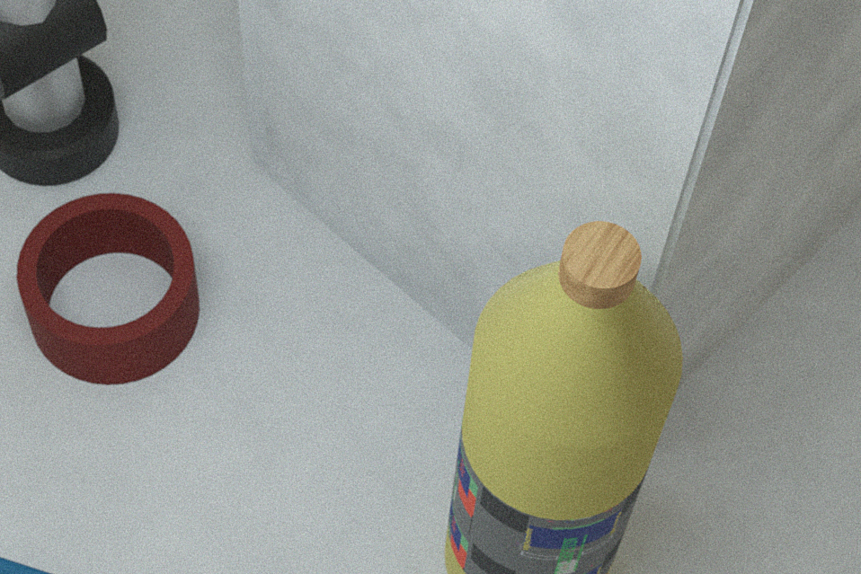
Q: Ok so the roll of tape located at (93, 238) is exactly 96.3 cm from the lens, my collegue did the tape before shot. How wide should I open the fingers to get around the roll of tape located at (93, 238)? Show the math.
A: Distance = 96.3 cm (as stated)
Edge pixels: (23, 306), (195, 271)
Span in the image = sqrt((195 - 23)**2 + (306 - 271)**2) = 176 px
Focal length ~ 1760 px
Actual span = distance * span in the image / focal length = 96.3 * 176 / 1760 = 9.6 cm
